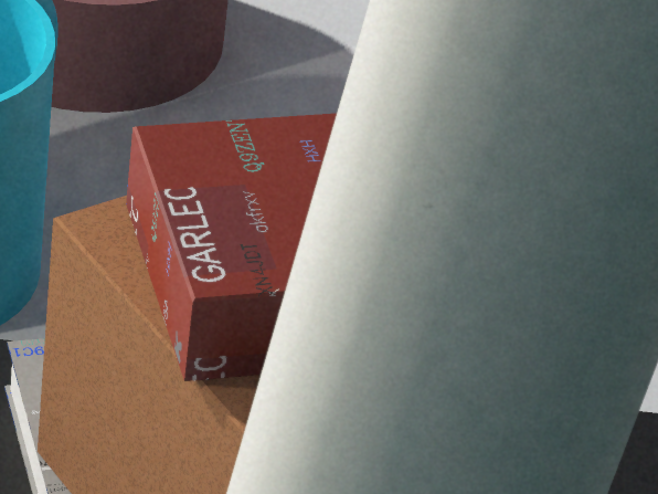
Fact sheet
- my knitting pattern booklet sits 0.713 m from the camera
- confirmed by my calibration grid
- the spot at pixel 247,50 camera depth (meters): 1.212
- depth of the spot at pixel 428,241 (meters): 0.496
